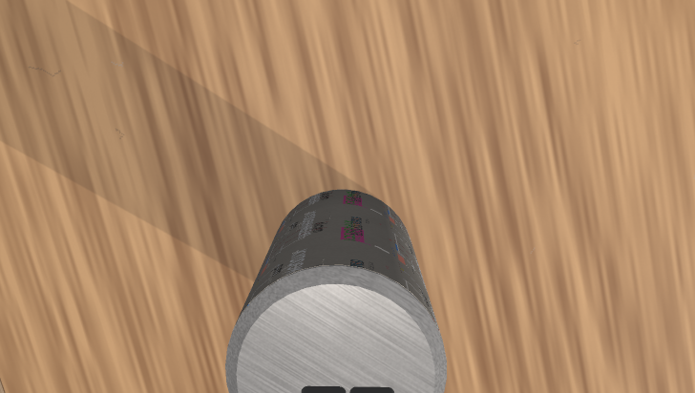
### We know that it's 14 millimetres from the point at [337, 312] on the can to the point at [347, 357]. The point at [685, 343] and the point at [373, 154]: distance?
around 177 millimetres

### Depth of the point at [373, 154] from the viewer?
around 299 millimetres

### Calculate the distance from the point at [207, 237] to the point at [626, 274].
around 199 millimetres

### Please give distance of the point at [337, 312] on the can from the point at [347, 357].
14 millimetres

